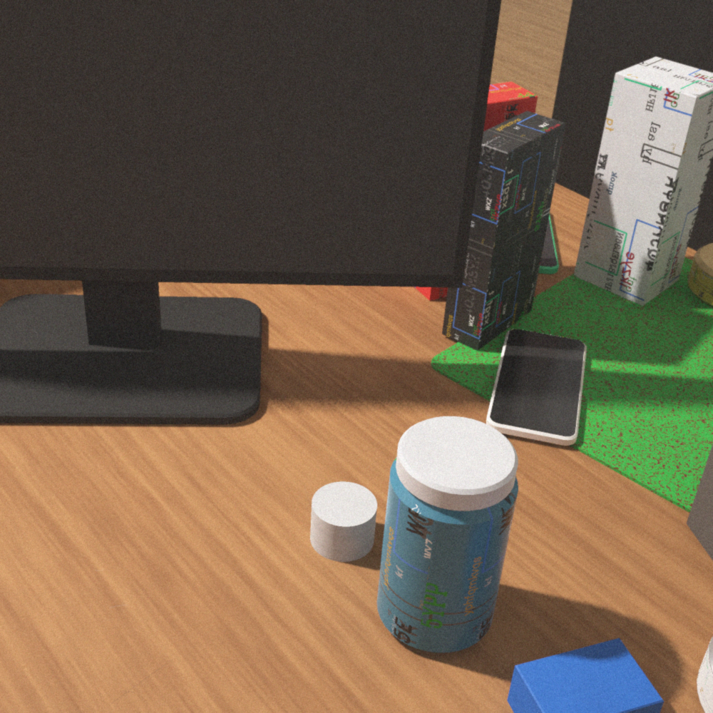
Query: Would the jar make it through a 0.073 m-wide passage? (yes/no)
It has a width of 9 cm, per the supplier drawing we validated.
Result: no
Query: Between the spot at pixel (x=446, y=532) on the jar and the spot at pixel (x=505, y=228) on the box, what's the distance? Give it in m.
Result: 0.448 m
